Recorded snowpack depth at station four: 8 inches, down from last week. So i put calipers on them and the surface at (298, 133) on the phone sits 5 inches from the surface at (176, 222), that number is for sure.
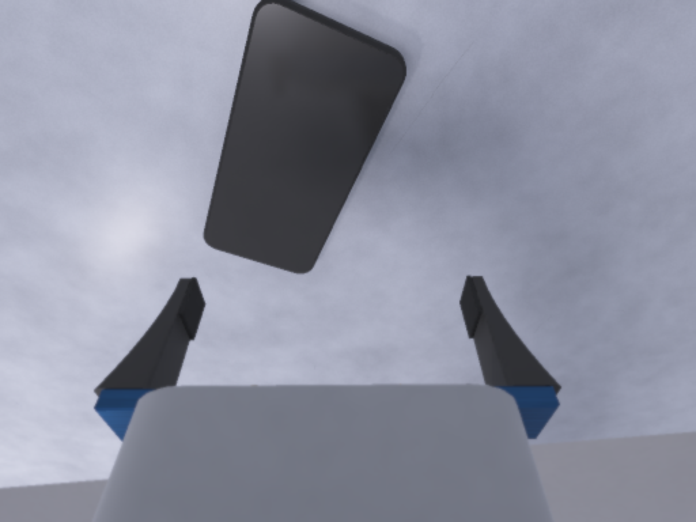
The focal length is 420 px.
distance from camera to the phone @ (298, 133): 10.1 inches.
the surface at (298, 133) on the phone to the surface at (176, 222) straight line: 5 inches.
